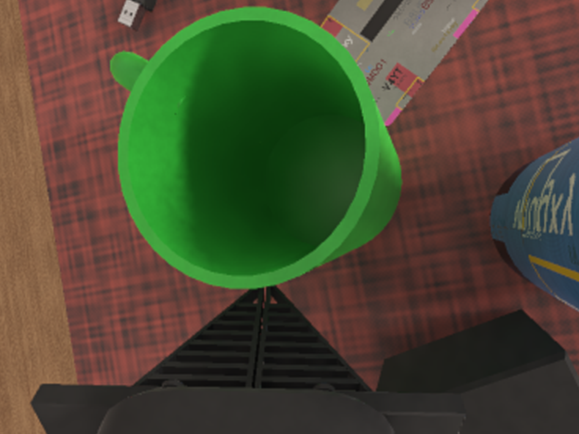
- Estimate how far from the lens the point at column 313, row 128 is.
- 19.8cm
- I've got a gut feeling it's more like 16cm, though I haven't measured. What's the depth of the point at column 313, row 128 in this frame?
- 19.8cm
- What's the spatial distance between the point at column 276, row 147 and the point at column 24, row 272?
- 118.9cm
